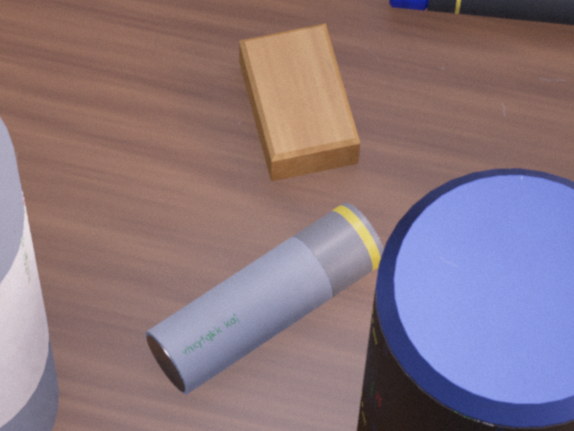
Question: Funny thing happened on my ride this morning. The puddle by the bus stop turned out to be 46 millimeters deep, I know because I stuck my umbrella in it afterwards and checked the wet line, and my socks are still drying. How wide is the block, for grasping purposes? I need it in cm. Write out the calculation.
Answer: Distance ≈ 66.7 cm
Edges: (253, 114), (344, 89)
Size in the image = √((344 - 253)² + (114 - 89)²) = 94 px
Focal length ≈ 2250 px
True size = distance · size in the image / focal length = 66.7 · 94 / 2250 = 2.8 cm
